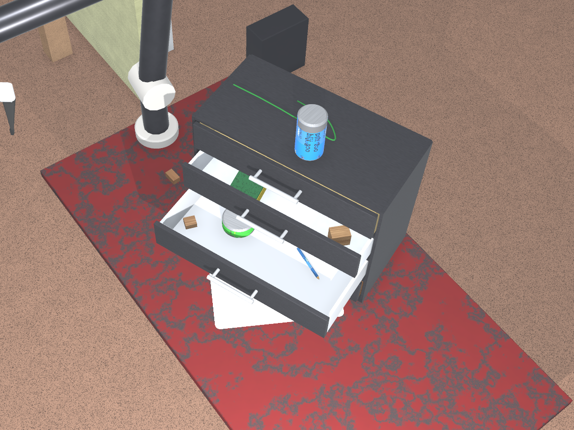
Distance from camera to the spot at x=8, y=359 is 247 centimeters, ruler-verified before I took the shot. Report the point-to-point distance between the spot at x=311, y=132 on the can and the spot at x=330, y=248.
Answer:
Approx. 23 centimeters.
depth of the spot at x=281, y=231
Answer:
Approx. 161 centimeters.
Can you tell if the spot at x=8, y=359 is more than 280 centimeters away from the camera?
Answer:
No.
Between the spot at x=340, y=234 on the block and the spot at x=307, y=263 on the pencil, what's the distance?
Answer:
Approx. 12 centimeters.
